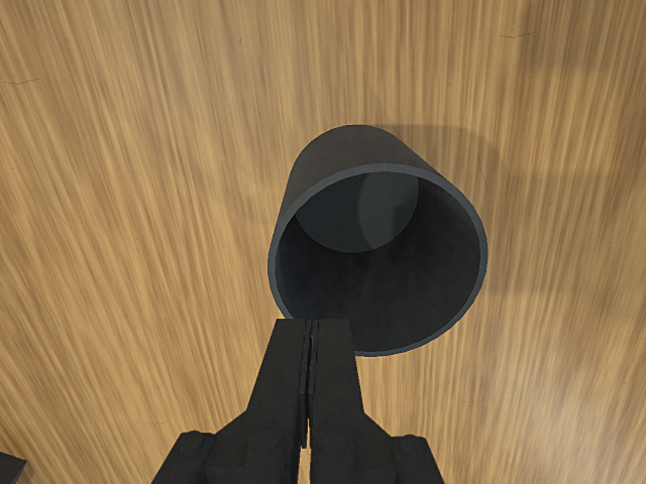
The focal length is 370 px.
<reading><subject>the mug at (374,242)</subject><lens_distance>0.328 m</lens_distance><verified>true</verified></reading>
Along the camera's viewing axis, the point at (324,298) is 0.252 m out.
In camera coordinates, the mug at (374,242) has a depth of 0.328 m.
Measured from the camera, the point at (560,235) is 0.333 m away.
